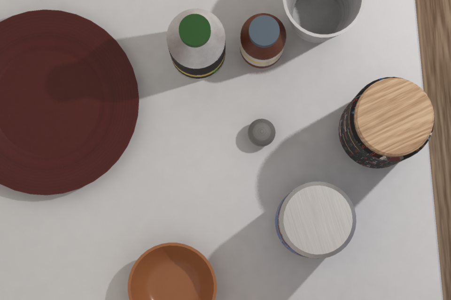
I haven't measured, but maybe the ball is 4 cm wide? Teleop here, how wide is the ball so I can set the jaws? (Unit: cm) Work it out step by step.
Distance ≈ 128.5 cm
Edges: (251, 142), (271, 122)
Size in pixels = √((271 − 251)² + (142 − 122)²) = 28 px
Focal length ≈ 1250 px
Actual size = distance × size in pixels ÷ focal length = 128.5 × 28 ÷ 1250 = 2.9 cm
